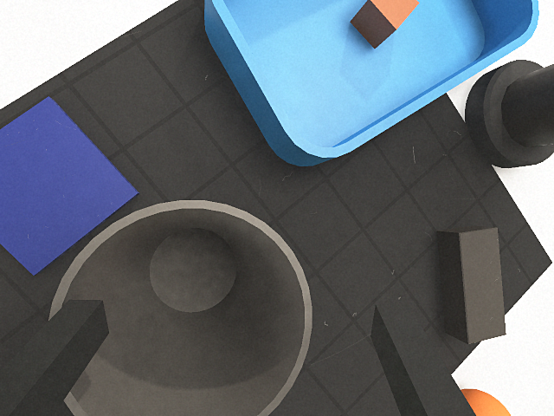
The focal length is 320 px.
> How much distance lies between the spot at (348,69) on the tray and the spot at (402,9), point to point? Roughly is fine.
A string stretched from the spot at (348,69) on the tray to the spot at (402,9) would measure 2 inches.
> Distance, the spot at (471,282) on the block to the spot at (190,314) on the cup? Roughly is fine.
Taking depth into account, the spot at (471,282) on the block and the spot at (190,314) on the cup are 8 inches apart.
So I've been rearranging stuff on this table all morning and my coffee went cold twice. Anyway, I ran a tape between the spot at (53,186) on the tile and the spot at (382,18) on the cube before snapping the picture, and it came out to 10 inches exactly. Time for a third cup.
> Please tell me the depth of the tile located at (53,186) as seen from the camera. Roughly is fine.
The depth at the tile located at (53,186) is 8 inches.
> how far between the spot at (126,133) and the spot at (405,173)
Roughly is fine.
Between the spot at (126,133) and the spot at (405,173), the distance is 9 inches.
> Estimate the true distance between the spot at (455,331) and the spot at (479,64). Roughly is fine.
Measured in 3D, the distance from the spot at (455,331) to the spot at (479,64) is 8 inches.
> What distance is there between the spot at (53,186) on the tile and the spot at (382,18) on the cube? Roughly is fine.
Measured in 3D, the distance from the spot at (53,186) on the tile to the spot at (382,18) on the cube is 10 inches.
